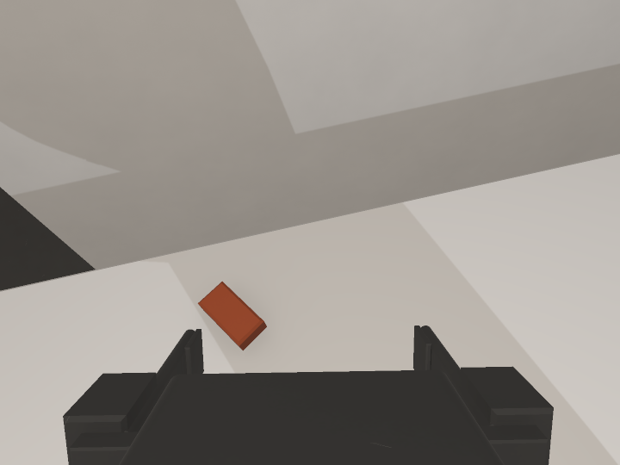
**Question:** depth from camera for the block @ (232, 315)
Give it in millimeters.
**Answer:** 220mm.

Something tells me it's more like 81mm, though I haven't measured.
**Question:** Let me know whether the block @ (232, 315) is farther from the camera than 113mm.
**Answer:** Yep.

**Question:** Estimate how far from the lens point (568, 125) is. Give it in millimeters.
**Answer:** 550mm.

